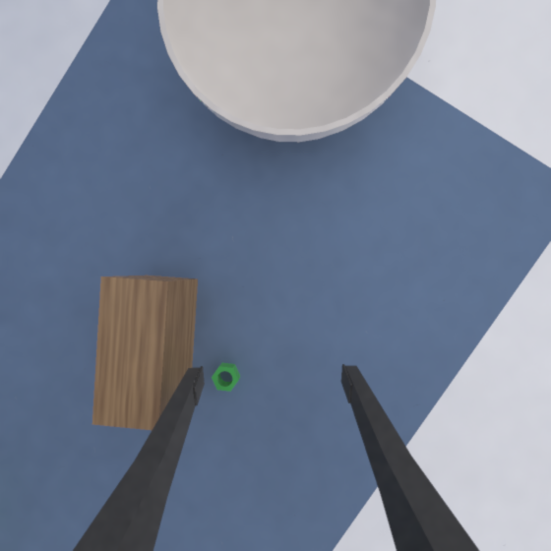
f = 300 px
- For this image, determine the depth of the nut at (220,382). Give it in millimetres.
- ~206 mm.
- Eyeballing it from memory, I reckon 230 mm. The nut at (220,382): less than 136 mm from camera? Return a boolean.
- False
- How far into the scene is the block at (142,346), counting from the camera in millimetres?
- ~159 mm.
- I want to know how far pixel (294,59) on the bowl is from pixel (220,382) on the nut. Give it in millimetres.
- ~224 mm.
